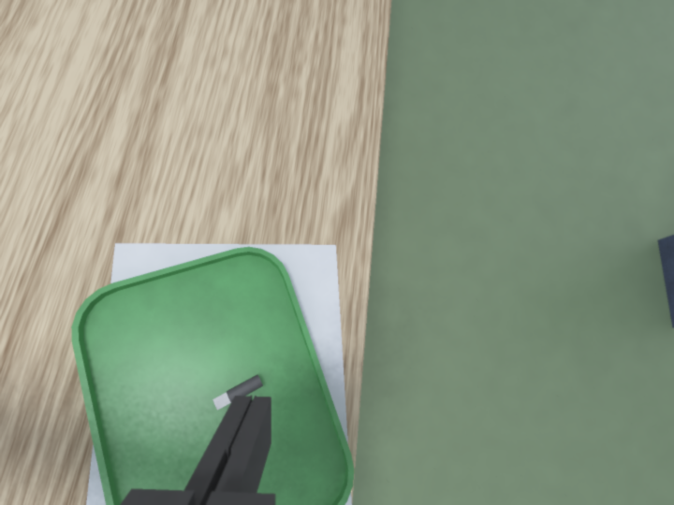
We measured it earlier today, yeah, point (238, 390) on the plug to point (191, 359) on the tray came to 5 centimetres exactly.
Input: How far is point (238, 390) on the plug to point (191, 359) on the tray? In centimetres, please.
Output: 5 centimetres
